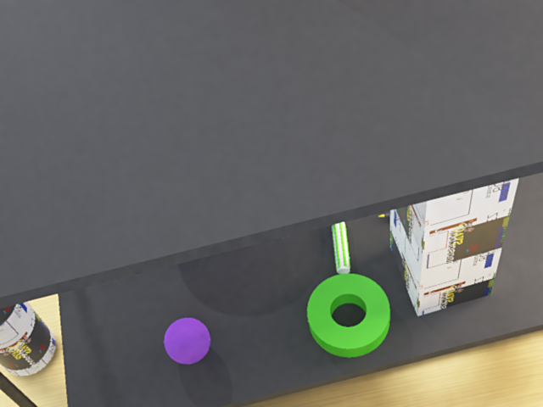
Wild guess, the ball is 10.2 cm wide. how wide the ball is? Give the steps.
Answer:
Depth ~ 71.1 cm
Endpoints: (165, 340), (209, 340)
Size in the image = 209 - 165 = 44 px
Focal length ~ 830 px
Actual size = depth * size in the image / focal length = 71.1 * 44 / 830 = 3.8 cm
